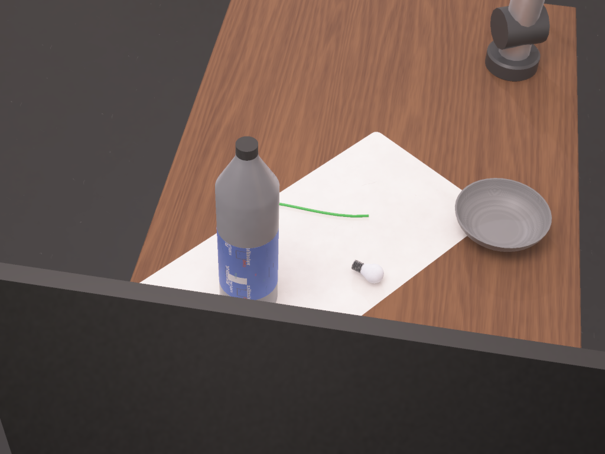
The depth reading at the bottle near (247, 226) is 1455 millimeters.
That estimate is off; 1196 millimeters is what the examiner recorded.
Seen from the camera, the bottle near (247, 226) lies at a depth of 1196 millimeters.
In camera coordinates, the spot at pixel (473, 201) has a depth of 1444 millimeters.
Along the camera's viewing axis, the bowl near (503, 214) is 1443 millimeters out.
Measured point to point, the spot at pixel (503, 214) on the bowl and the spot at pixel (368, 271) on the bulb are 222 millimeters apart.
